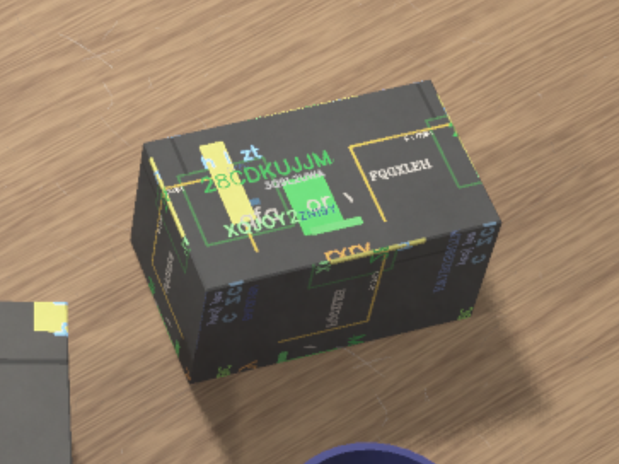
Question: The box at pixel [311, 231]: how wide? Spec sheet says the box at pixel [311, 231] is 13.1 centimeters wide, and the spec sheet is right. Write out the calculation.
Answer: True size = 13.1 cm (given)
No estimate is needed, so the answer is 13.1 cm.
